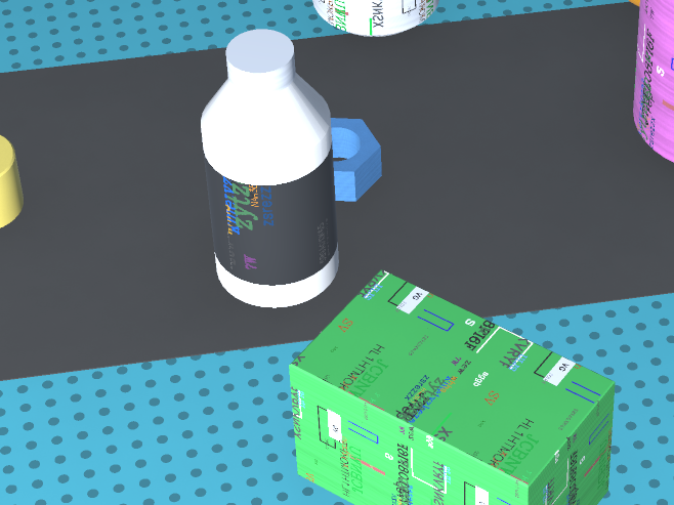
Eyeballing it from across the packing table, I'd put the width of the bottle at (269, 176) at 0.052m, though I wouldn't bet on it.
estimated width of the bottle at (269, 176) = 0.057m
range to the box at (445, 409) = 0.949m
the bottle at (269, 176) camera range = 1.031m
